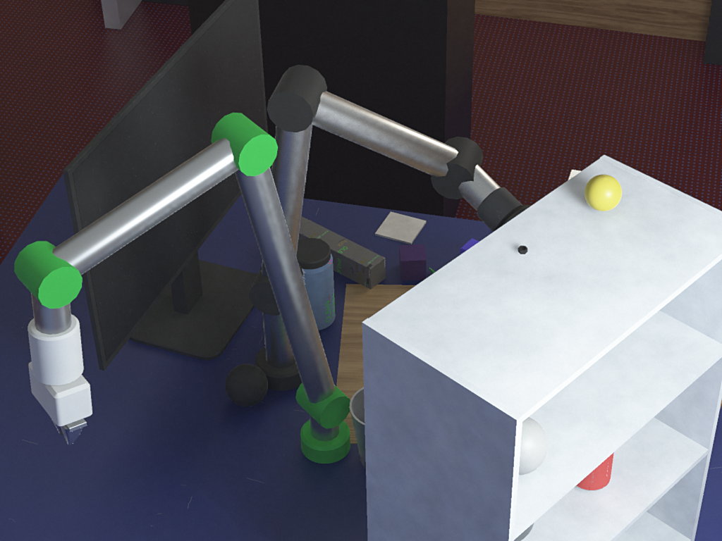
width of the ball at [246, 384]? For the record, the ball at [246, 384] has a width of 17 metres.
I think there's been a mix-up: it looks like 0.06 metres, not 17 metres.
